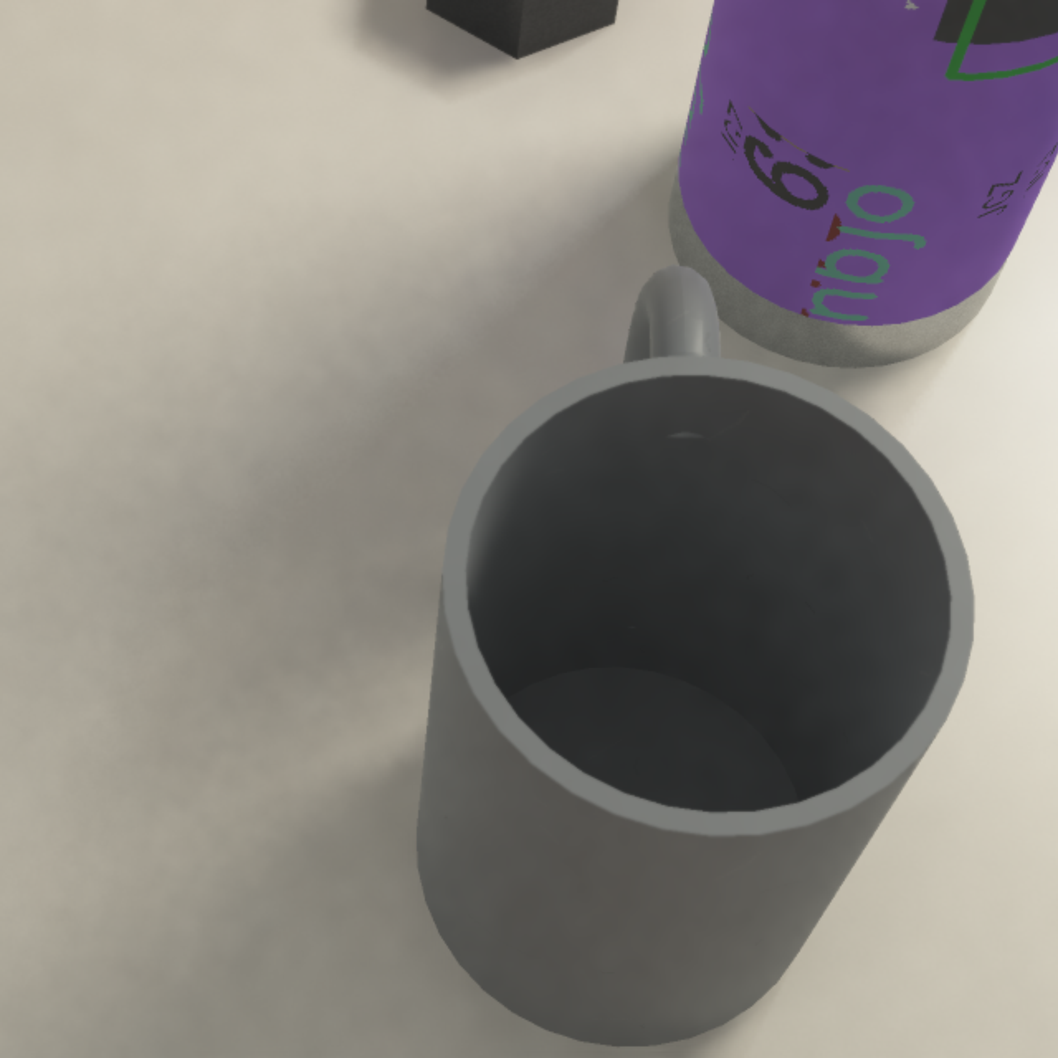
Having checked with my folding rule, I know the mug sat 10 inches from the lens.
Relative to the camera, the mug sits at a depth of 10 inches.
